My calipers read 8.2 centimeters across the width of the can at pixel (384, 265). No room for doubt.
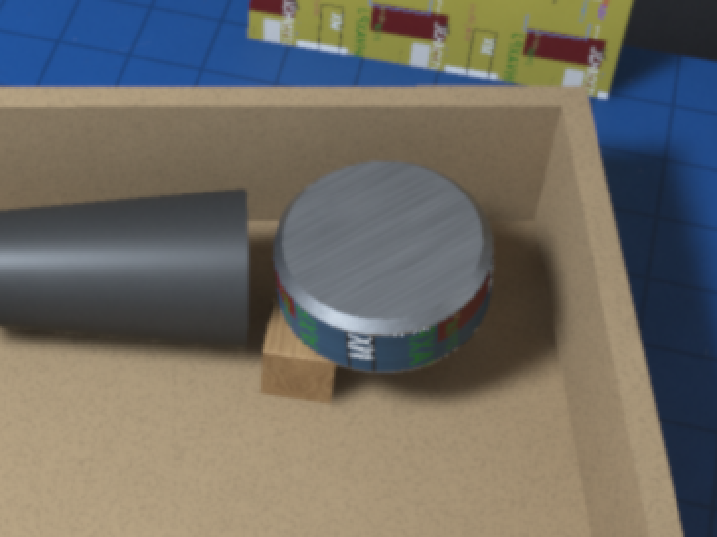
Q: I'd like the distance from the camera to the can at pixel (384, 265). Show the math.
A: Physical span = 8.2 cm (as stated)
Endpoints: (275, 266), (490, 266)
Span in the image = 490 - 275 = 215 px
Focal length ~ 1710 px
Distance from the camera = focal length * physical span / span in the image = 1710 * 8.2 / 215 = 65.2 cm
